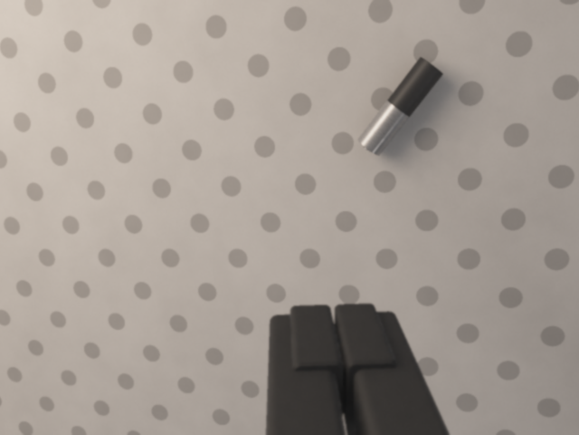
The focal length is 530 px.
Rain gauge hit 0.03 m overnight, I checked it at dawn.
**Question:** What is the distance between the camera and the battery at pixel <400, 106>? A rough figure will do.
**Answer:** around 0.34 m

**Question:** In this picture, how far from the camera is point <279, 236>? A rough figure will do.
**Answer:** around 0.4 m

